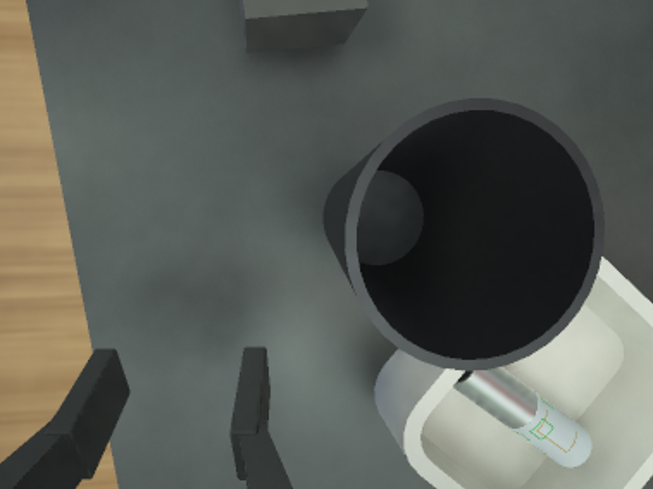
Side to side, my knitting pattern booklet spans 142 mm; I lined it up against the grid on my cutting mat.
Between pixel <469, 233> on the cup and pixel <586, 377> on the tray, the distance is 118 mm.
